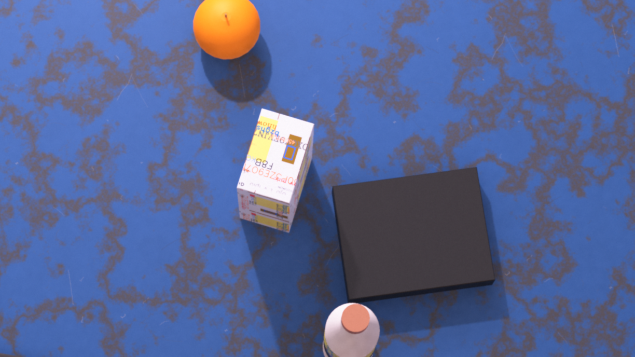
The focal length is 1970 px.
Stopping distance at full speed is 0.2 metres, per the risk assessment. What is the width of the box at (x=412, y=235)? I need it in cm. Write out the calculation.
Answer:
Distance from the camera ≈ 230.1 cm
Edges: (339, 245), (485, 225)
Size in the image = sqrt((485 - 339)^2 + (245 - 225)^2) = 147 px
Real size = distance from the camera * size in the image / focal length = 230.1 * 147 / 1970 = 17.2 cm
